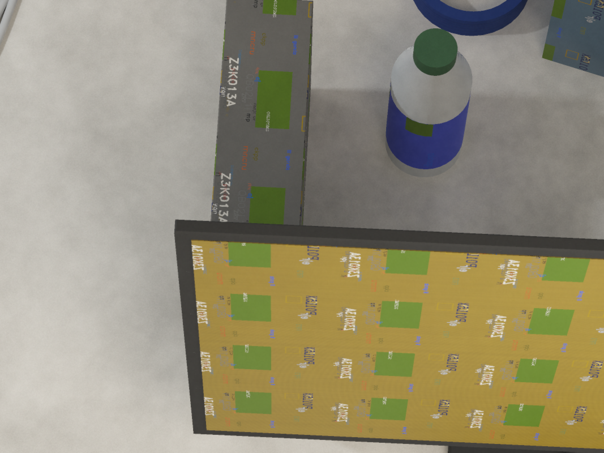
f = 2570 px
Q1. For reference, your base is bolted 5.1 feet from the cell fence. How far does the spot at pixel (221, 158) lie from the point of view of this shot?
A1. 5.7 feet.

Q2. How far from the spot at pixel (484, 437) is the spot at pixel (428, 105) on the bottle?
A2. 0.8 feet.

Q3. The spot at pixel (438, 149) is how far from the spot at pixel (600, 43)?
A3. 0.5 feet.

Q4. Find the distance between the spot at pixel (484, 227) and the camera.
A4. 6.2 feet.

